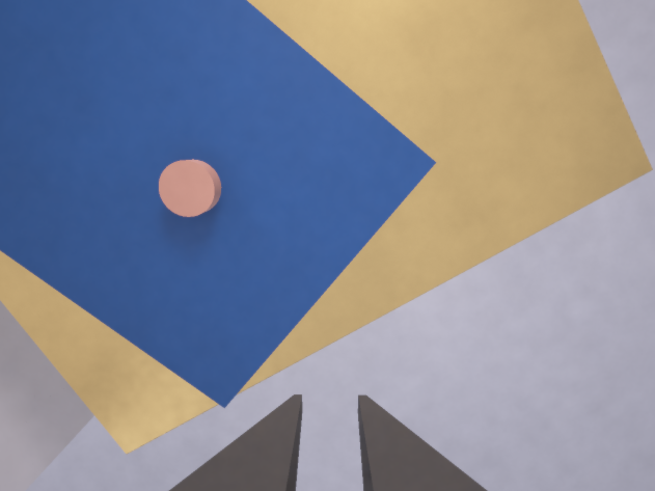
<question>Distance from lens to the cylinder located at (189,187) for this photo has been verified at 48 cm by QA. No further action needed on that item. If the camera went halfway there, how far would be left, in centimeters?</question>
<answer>24 cm.</answer>
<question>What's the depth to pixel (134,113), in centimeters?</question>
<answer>48.7 cm.</answer>
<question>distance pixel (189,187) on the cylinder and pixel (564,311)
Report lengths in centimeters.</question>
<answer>159.4 cm.</answer>
